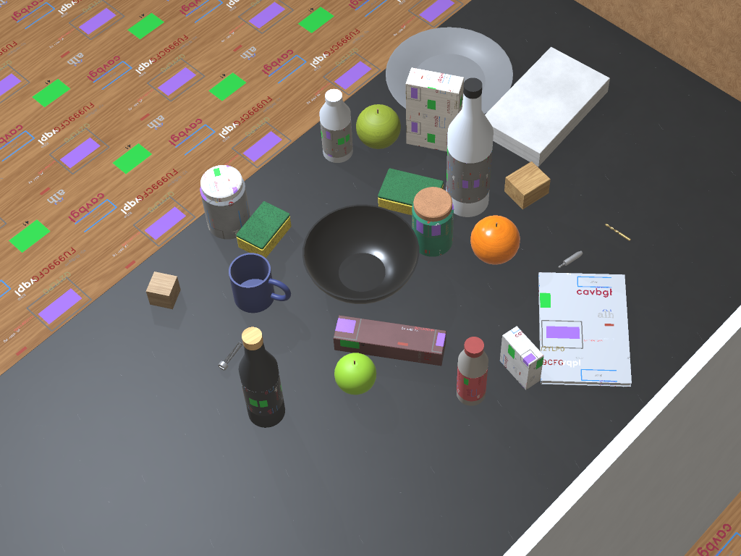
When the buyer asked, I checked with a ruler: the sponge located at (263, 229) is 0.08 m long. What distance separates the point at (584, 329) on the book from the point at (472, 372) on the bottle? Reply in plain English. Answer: I get 0.21 m.
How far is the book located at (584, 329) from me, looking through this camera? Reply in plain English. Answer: 1.88 m.
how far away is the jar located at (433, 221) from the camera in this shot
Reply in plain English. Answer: It's 1.89 m away.
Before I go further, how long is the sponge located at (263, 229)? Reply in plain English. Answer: 0.08 m end to end.
